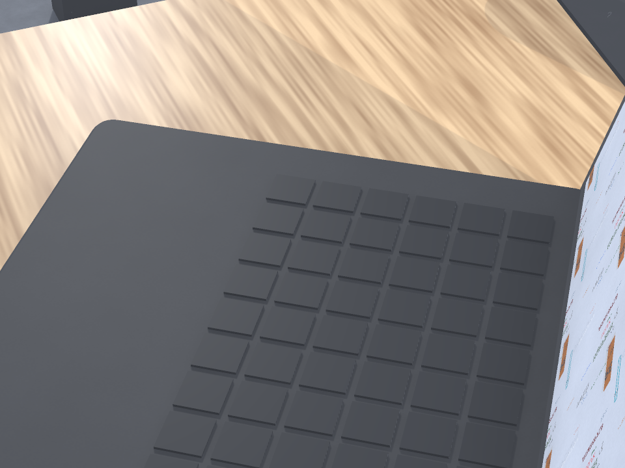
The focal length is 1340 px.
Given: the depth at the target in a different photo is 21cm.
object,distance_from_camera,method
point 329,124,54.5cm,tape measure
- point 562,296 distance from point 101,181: 17.4cm
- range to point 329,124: 54.5cm
